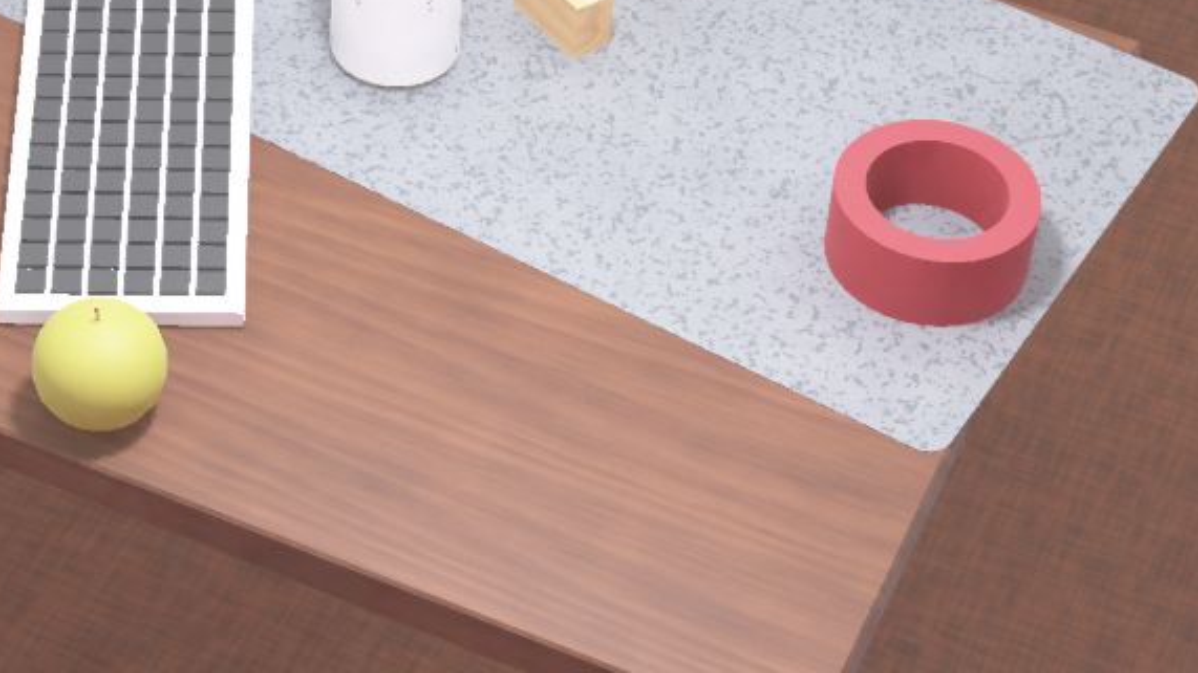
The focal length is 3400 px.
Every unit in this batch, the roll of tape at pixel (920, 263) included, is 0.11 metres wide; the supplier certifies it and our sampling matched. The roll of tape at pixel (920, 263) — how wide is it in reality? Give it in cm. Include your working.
True size ≈ 11.0 cm (as stated)
No estimate is needed, so the answer is 11.0 cm.
